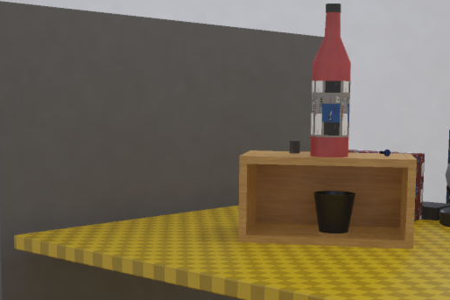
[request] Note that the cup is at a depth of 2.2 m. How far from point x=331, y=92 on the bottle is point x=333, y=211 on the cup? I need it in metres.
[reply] 0.32 m.
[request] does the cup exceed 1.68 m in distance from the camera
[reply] Yes.
